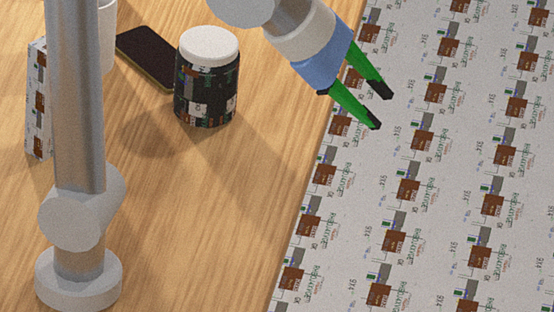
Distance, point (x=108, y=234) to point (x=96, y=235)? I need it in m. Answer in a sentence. The straight-line distance between point (x=108, y=234) and point (x=96, y=235) is 0.21 m.
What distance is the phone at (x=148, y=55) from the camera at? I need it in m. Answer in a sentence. The range from the camera to the phone at (x=148, y=55) is 4.5 m.
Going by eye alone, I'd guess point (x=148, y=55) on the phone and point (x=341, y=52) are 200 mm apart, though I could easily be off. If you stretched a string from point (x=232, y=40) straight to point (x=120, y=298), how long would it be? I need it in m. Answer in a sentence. The Euclidean distance from point (x=232, y=40) to point (x=120, y=298) measures 0.44 m.
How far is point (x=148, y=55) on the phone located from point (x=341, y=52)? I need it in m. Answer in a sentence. Taking depth into account, point (x=148, y=55) on the phone and point (x=341, y=52) are 0.81 m apart.
